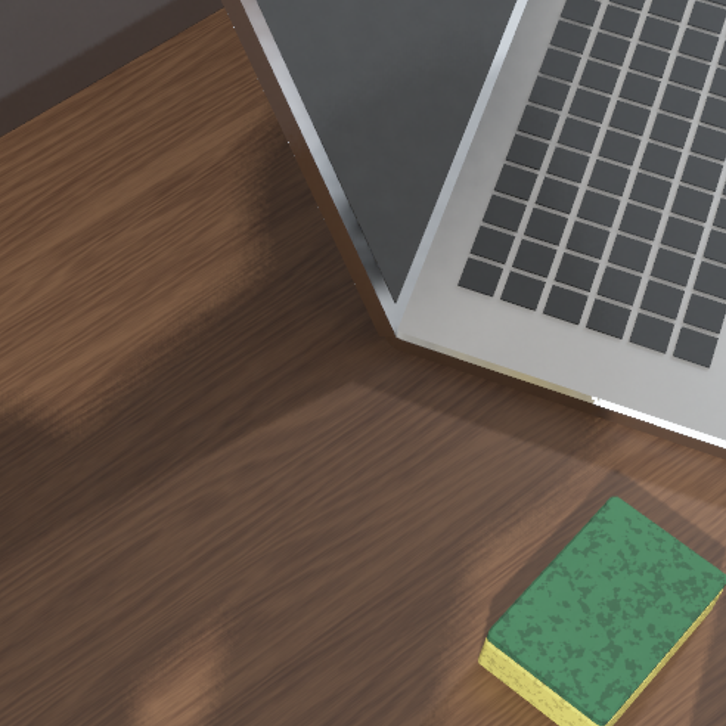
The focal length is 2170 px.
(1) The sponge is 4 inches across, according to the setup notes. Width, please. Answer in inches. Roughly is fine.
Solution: 4 inches
